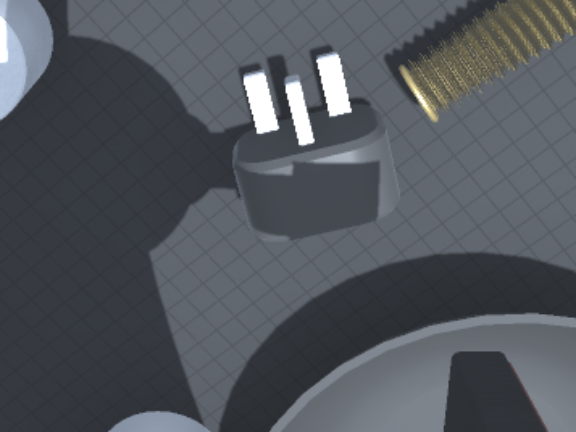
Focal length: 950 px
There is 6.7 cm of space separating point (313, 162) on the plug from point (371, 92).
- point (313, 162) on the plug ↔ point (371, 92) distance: 6.7 cm
